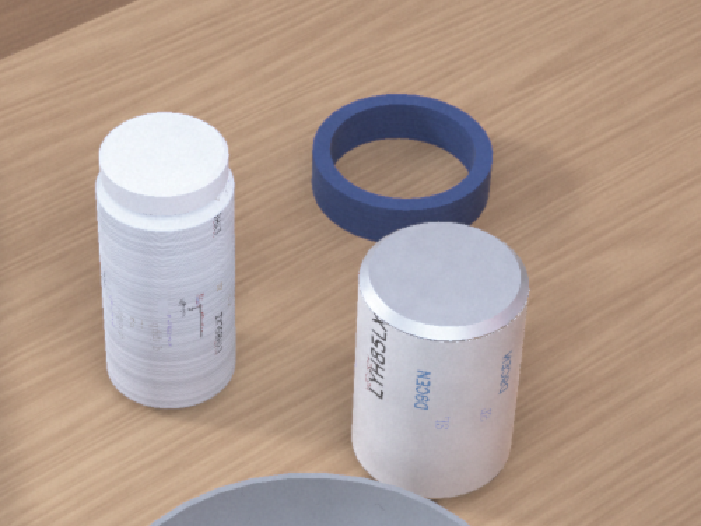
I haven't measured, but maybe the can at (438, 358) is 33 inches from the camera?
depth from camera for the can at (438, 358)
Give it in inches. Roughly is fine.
Estimated at 37 inches.
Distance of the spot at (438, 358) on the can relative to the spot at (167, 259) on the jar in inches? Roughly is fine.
5 inches or so.
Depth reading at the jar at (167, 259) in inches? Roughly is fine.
That's 38 inches.
